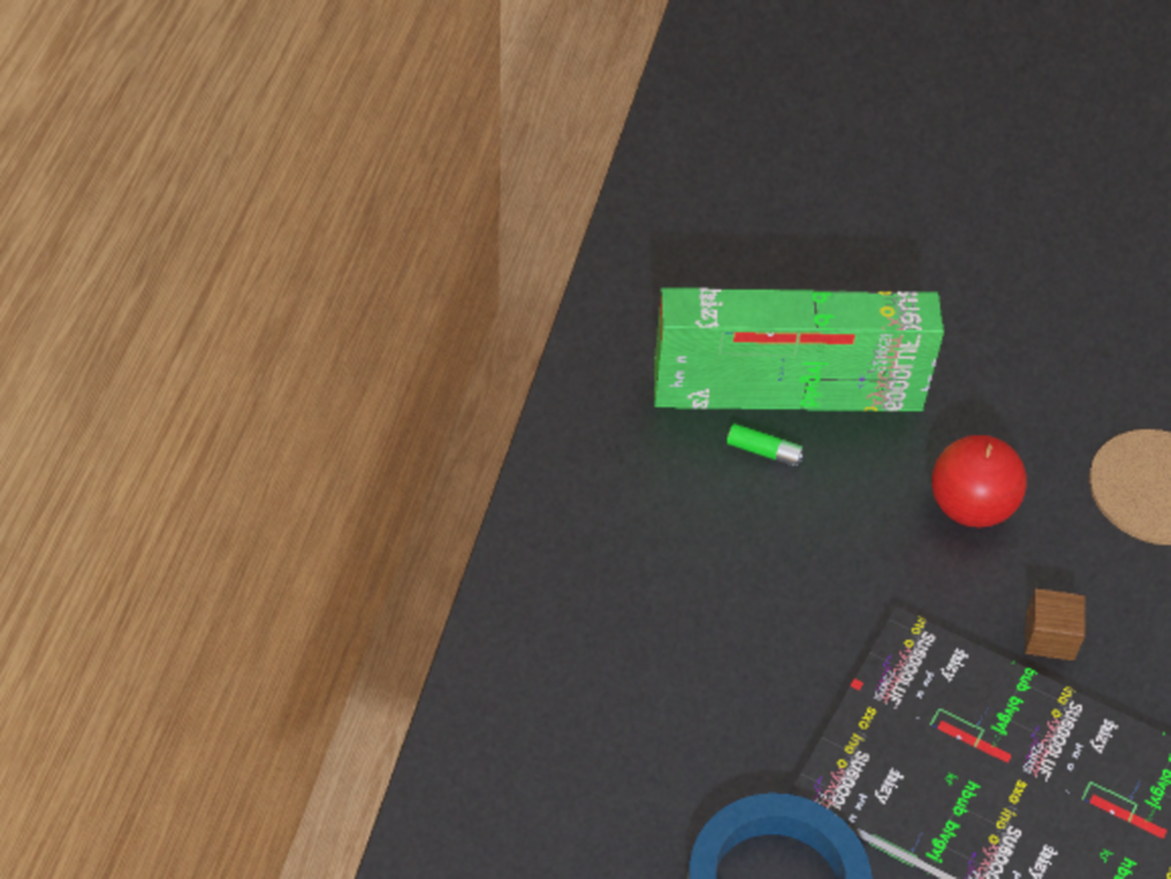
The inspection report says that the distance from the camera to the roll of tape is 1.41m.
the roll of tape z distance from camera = 1.41m
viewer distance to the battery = 1.61m
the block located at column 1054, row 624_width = 0.04m
